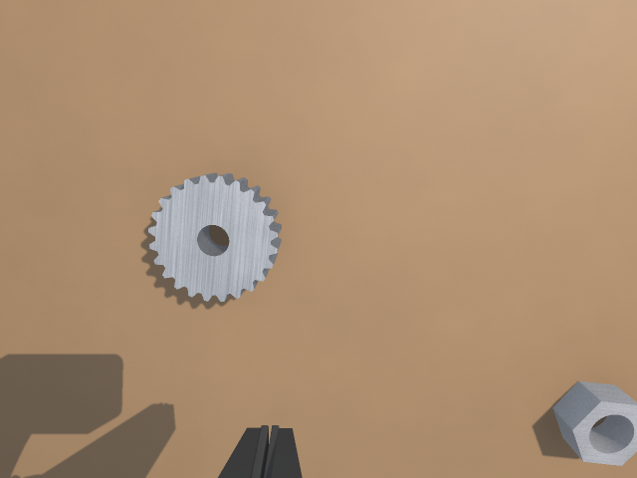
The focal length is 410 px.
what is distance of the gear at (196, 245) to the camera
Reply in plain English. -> Relative to the camera, the gear at (196, 245) sits at a depth of 17 centimeters.
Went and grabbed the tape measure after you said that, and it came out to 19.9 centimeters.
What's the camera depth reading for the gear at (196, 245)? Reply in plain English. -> Seen from the camera, the gear at (196, 245) lies at a depth of 19.9 centimeters.
